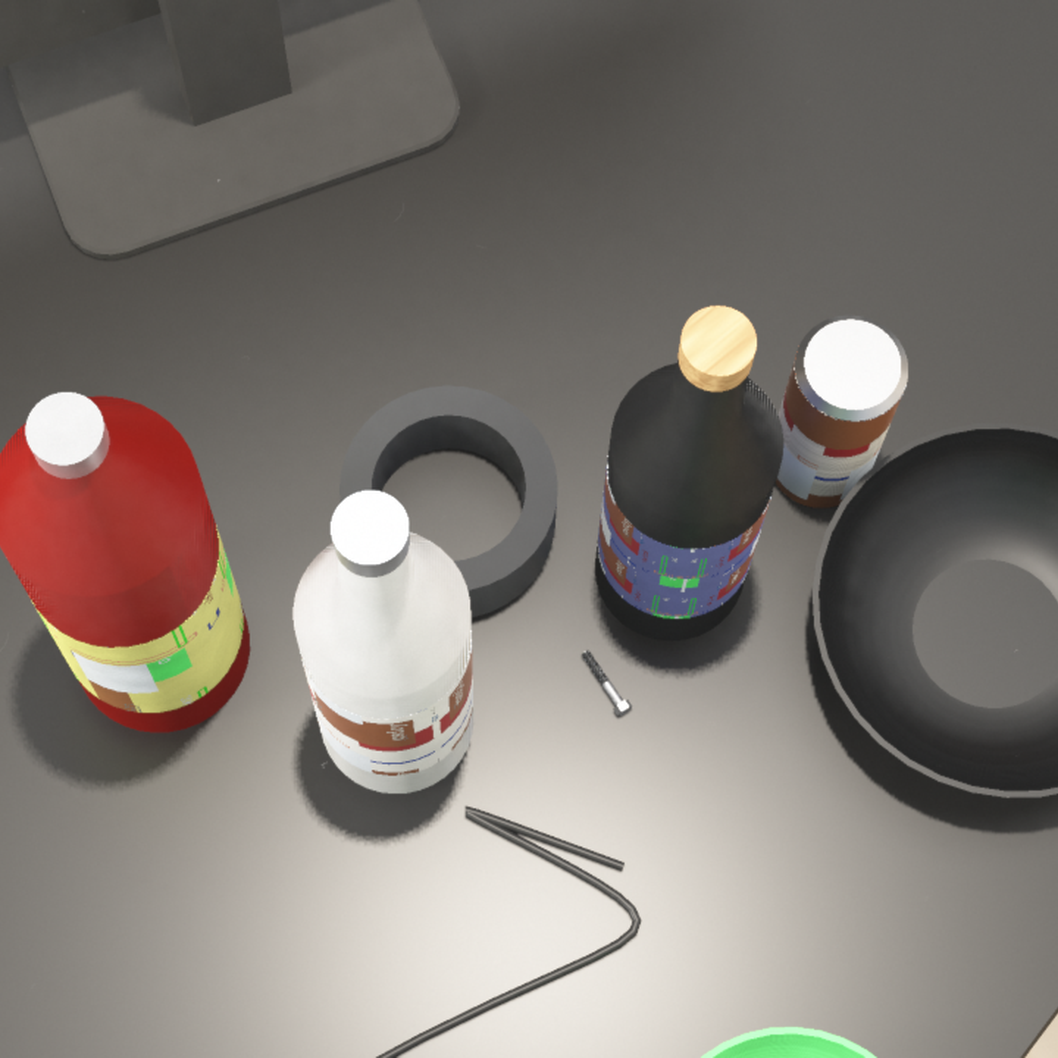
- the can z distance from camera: 119.8 cm
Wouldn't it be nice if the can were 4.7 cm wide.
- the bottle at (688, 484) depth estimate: 110.6 cm
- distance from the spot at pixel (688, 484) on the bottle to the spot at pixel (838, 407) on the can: 12.4 cm
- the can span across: 5.1 cm
